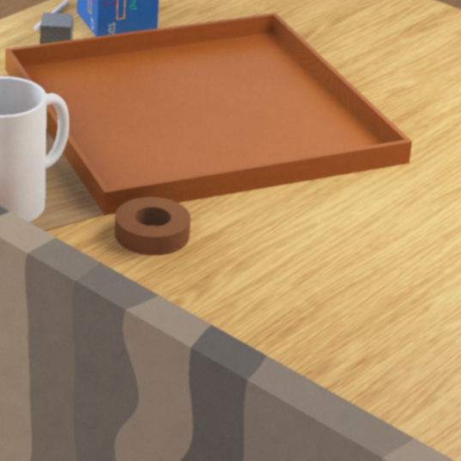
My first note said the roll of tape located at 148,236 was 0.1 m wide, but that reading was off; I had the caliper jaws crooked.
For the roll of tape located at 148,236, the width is 0.07 m.
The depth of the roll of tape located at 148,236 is 1.41 m.
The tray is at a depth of 1.65 m.
